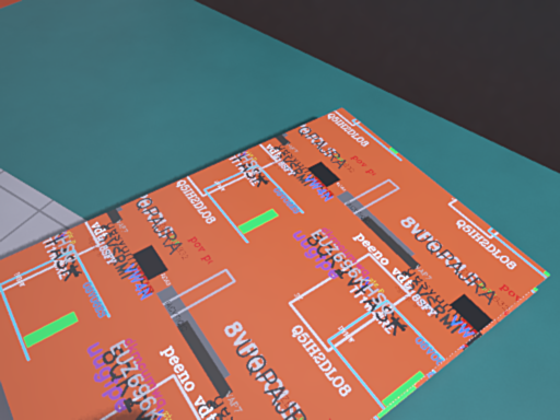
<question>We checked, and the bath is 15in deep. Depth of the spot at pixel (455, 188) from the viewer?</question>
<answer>I'd say 10.9in.</answer>
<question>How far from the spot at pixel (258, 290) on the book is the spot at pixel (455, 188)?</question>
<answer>I get 5.4in.</answer>
